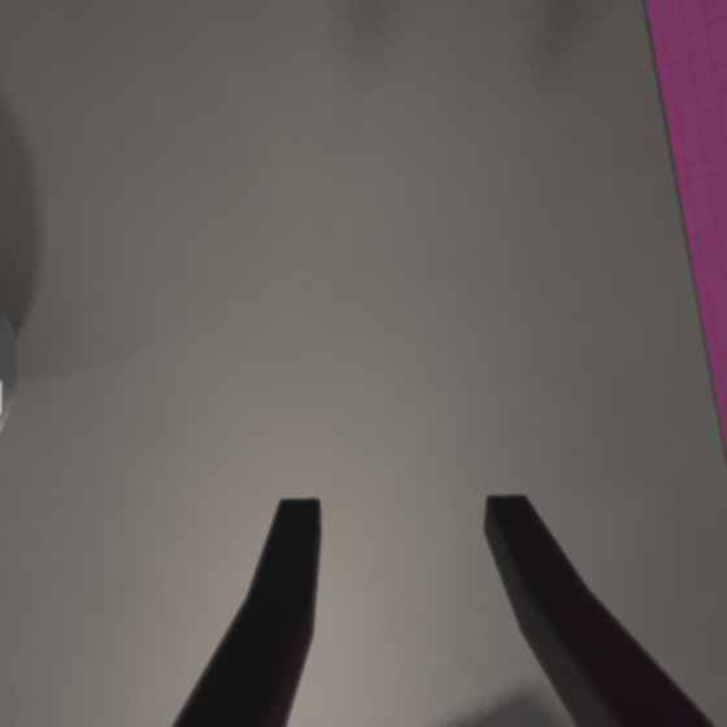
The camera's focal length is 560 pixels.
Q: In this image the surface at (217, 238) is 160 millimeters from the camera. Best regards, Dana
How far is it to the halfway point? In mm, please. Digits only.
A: 80
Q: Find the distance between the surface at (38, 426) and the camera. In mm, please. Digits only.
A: 186
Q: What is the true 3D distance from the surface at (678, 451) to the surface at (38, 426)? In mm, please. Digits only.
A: 216
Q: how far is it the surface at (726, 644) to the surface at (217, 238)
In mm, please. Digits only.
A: 251
